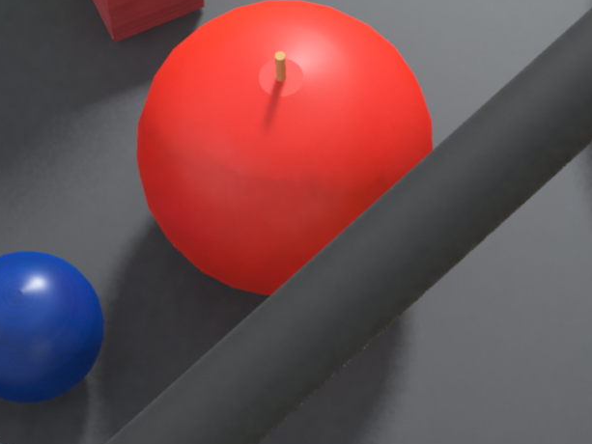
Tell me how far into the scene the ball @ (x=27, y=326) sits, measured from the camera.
around 58.1 centimetres
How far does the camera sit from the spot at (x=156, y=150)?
around 58.5 centimetres
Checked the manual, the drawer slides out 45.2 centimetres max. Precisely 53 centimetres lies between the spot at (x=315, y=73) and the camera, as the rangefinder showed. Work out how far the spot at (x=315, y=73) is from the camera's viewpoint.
53 centimetres
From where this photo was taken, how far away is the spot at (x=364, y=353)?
around 56.9 centimetres
